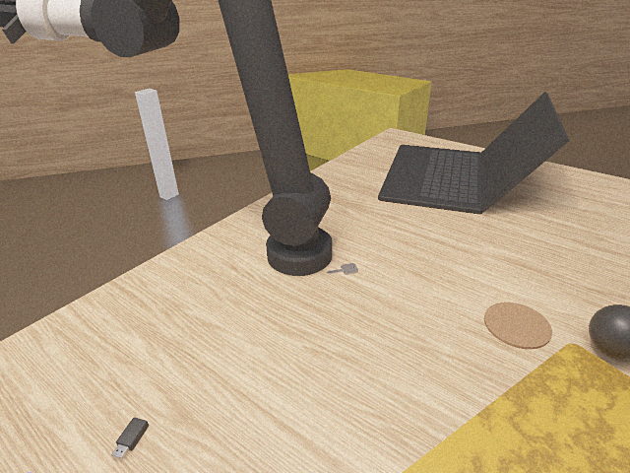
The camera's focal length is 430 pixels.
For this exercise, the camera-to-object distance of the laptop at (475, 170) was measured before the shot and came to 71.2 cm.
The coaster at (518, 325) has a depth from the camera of 42.3 cm.
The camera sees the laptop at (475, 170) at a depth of 71.2 cm.
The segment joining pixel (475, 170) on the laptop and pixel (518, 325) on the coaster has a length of 35.7 cm.
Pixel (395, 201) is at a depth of 64.1 cm.
